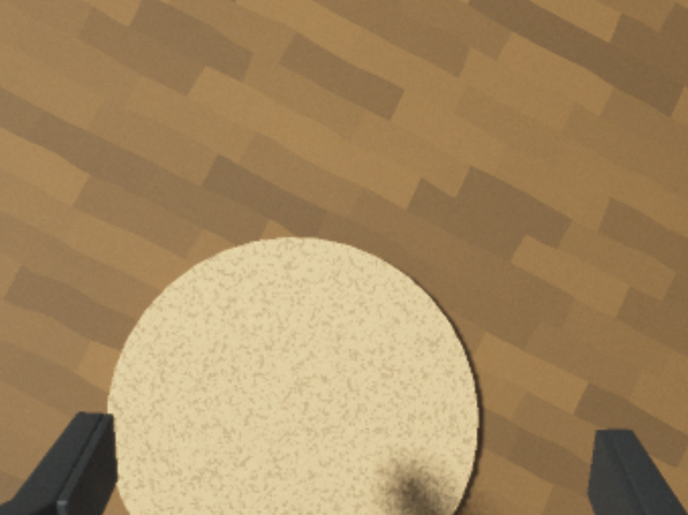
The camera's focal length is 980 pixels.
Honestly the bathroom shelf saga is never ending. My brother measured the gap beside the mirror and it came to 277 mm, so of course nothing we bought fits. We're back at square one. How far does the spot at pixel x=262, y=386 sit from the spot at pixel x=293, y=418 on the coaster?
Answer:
12 mm
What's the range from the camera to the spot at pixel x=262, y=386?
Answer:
257 mm
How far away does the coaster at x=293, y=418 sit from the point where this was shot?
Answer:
257 mm
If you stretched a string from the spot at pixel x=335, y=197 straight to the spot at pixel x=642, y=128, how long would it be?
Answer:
90 mm
